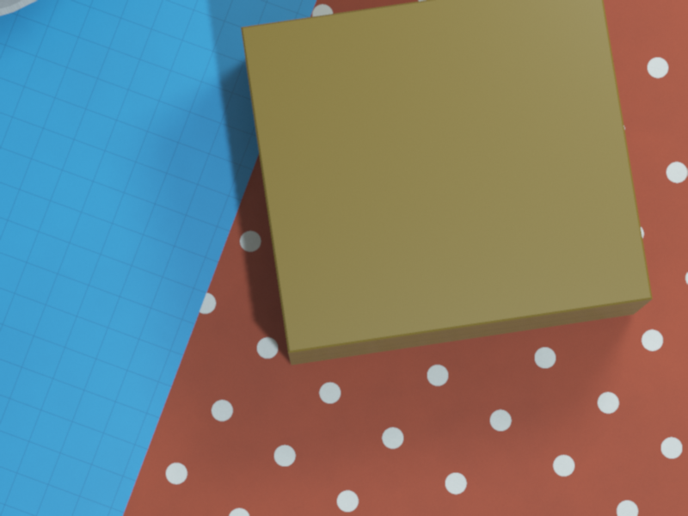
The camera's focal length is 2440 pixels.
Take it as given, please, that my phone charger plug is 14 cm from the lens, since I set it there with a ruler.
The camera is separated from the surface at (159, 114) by 112 cm.
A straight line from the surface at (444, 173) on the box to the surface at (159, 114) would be 15 cm long.
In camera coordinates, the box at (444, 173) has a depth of 105 cm.
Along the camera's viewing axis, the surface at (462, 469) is 110 cm out.
